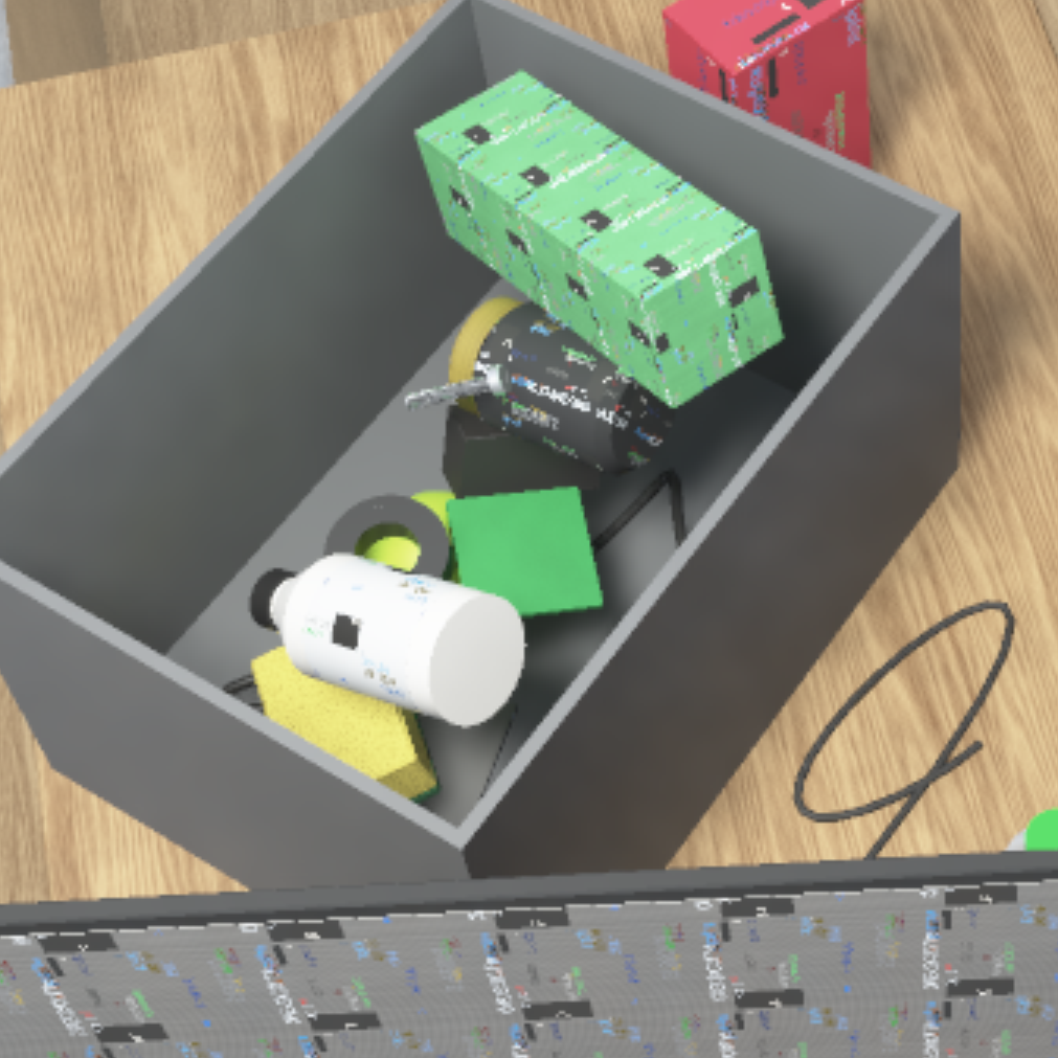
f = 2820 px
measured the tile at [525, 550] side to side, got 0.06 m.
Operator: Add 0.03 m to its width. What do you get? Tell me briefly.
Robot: That would be 0.09 m.
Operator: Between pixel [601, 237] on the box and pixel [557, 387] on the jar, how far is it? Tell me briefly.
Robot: Straight-line distance, pixel [557, 387] on the jar to pixel [601, 237] on the box: 0.08 m.
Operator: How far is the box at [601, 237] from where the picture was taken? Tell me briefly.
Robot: The range from the camera to the box at [601, 237] is 1.2 m.
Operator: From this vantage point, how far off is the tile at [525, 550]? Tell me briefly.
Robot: Relative to the camera, the tile at [525, 550] sits at a depth of 1.29 m.
